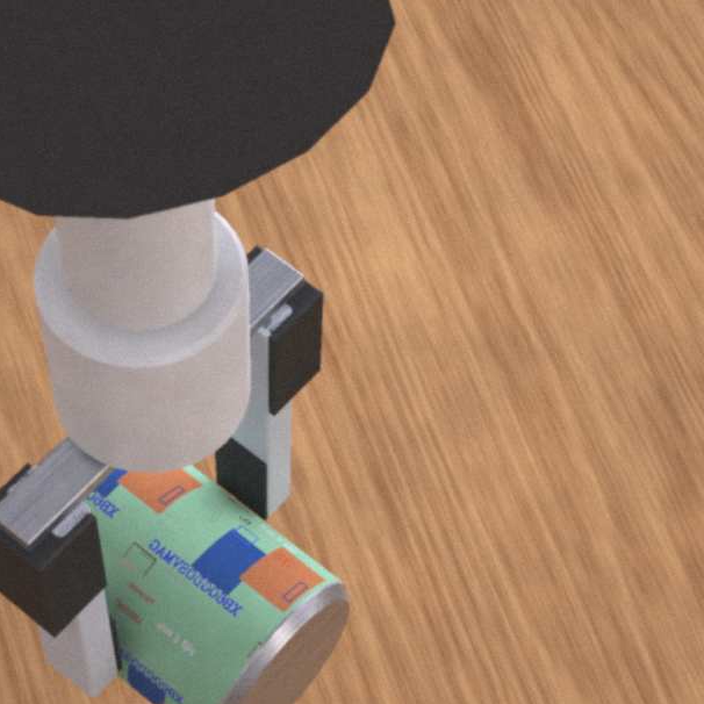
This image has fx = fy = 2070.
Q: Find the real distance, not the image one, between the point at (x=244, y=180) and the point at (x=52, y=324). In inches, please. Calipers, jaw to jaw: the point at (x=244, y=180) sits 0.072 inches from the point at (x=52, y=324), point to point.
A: I think there's been a mix-up: it looks like 4.8 inches, not 0.072 inches.
